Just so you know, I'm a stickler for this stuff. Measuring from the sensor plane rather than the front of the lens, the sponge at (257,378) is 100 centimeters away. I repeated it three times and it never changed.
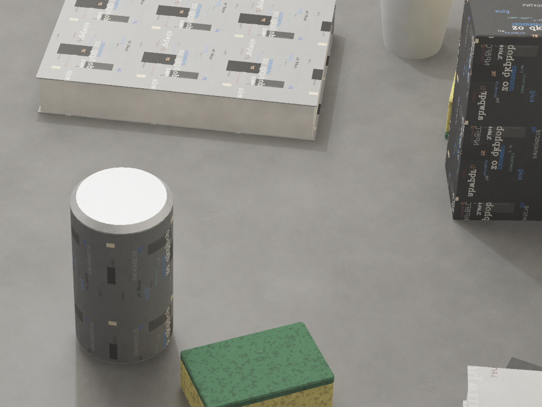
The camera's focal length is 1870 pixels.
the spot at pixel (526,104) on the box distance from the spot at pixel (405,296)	13.3 centimeters
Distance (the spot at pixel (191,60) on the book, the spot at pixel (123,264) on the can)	26.2 centimeters
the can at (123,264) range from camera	99.1 centimeters
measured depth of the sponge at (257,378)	100 centimeters
